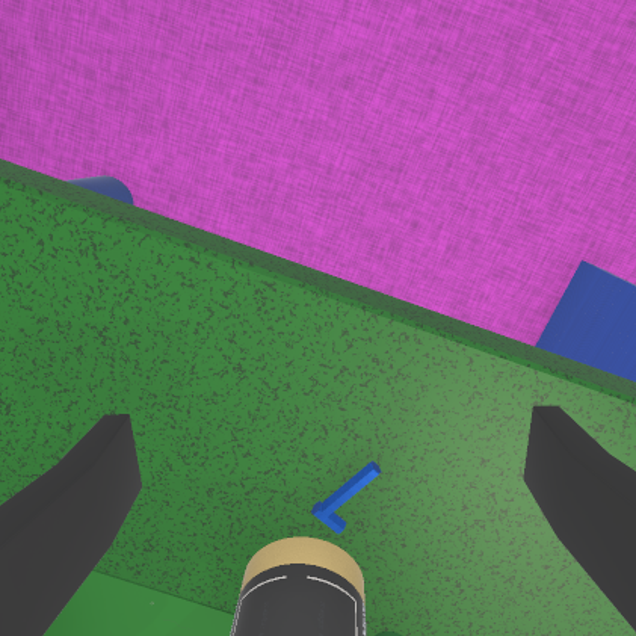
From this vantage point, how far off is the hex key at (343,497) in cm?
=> 21 cm
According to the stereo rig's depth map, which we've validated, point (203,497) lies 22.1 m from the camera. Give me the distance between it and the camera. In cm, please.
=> It looks closer to 22.1 cm, so I'd double-check that 22.1 m.
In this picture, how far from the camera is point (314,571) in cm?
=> 20.9 cm
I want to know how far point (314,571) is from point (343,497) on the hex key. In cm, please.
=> 3.3 cm
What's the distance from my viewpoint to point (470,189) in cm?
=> 79.7 cm
